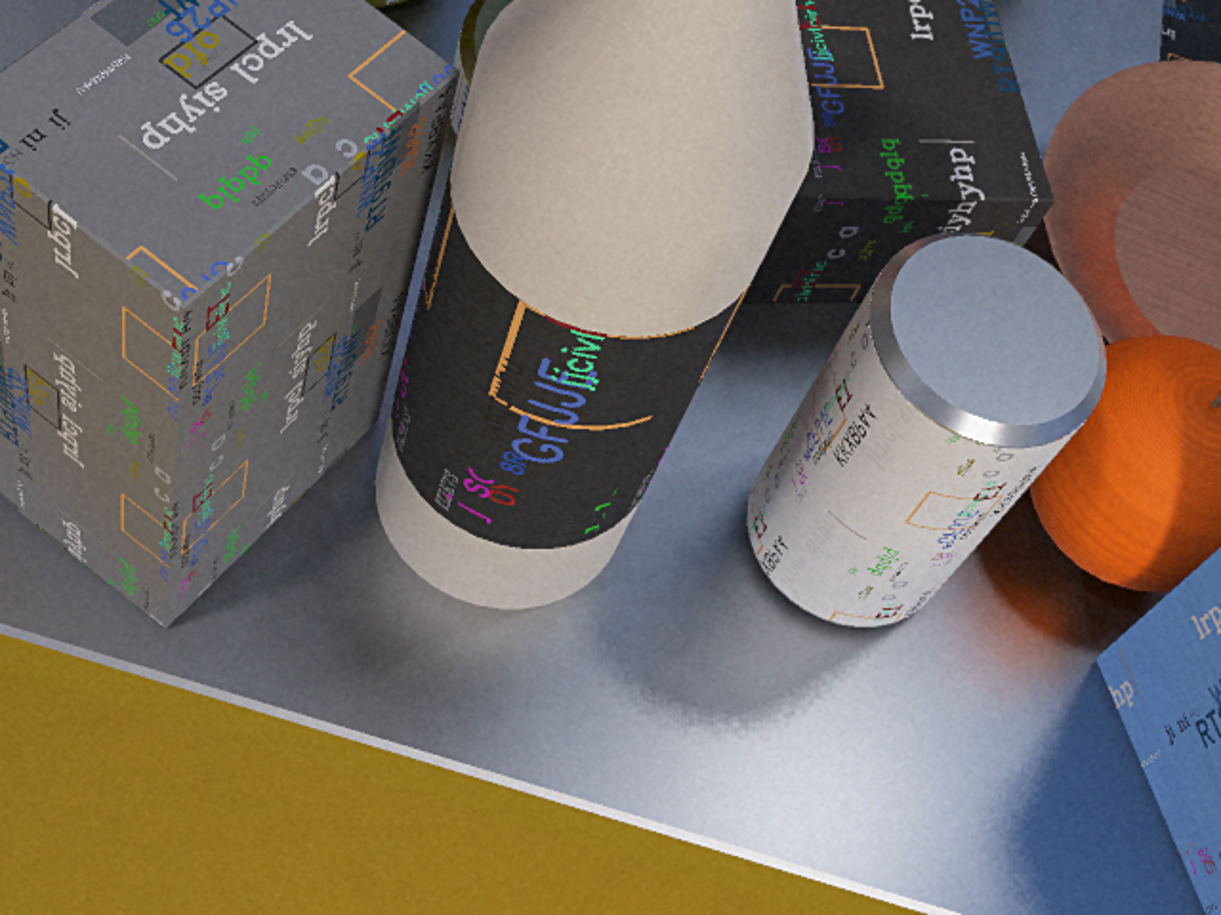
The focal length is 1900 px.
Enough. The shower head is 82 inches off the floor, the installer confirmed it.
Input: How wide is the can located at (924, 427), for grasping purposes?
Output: 2.5 inches
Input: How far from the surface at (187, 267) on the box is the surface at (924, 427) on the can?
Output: 7.5 inches
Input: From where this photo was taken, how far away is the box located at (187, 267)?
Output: 15.4 inches
